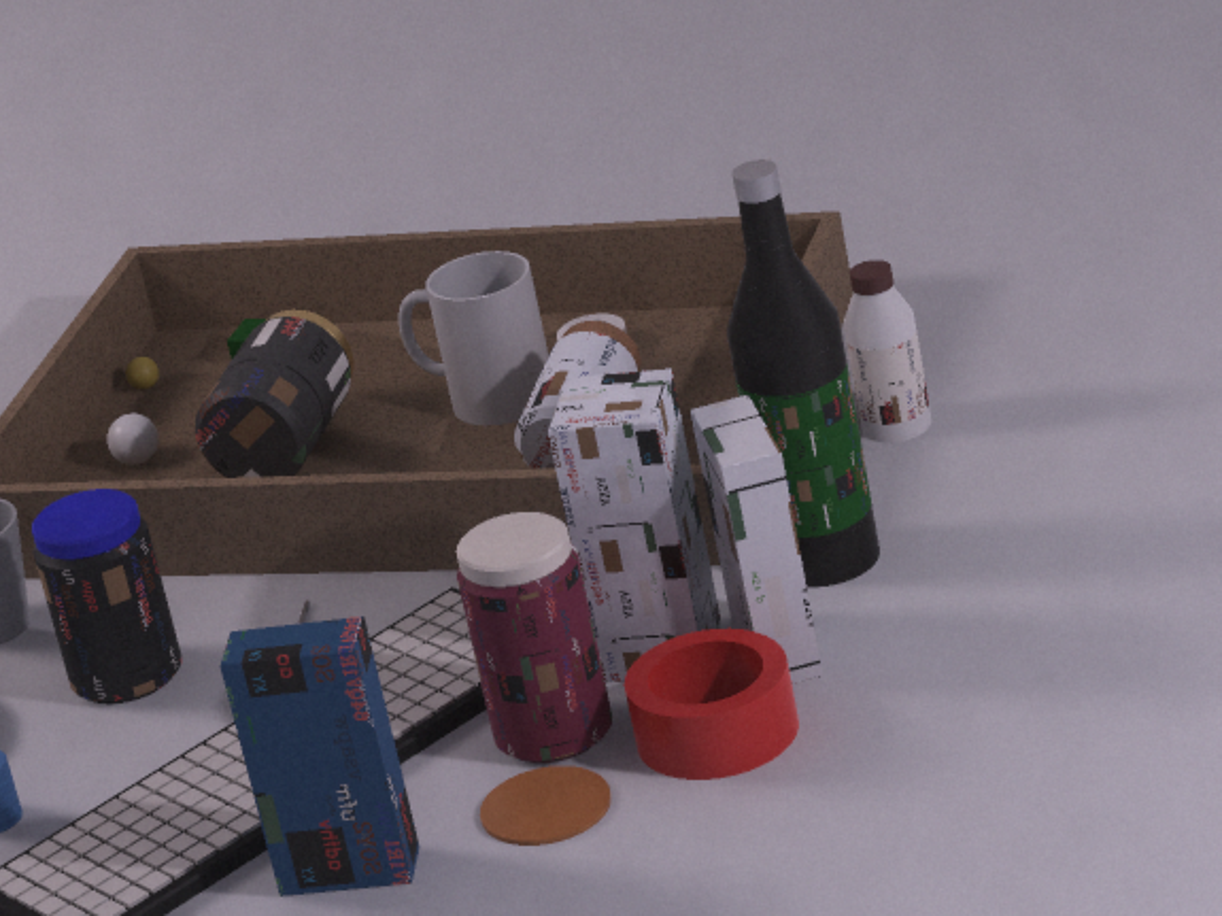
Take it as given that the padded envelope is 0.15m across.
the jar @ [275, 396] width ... 0.09m
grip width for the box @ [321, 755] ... 0.09m
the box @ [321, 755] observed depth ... 2.65m
